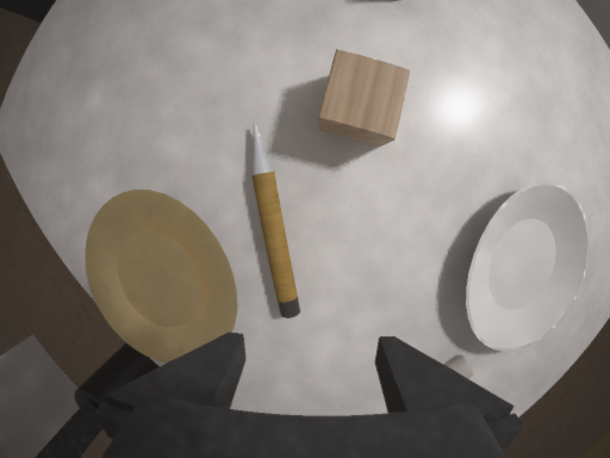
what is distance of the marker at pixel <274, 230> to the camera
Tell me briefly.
19.4 centimetres.
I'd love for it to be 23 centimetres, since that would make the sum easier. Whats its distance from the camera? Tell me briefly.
Looks like 19.4 centimetres.
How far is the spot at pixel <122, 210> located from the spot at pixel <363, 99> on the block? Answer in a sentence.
I'd say 20.7 centimetres.
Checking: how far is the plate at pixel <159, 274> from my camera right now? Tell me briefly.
About 22.1 centimetres from the camera.
